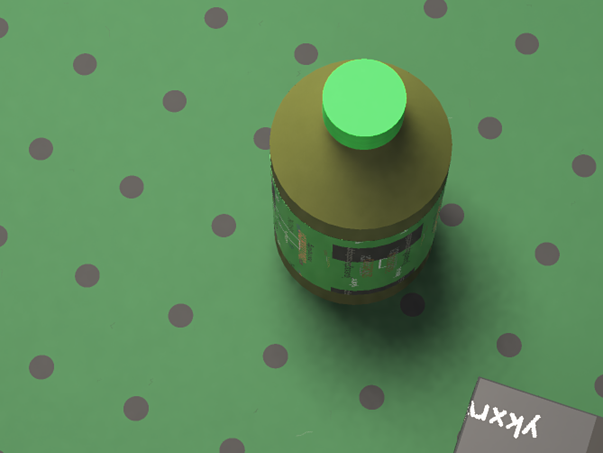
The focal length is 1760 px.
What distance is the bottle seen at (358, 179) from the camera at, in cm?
64.9cm.

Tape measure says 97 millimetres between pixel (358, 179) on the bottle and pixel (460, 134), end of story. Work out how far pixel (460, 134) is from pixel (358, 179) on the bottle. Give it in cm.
9.7cm.

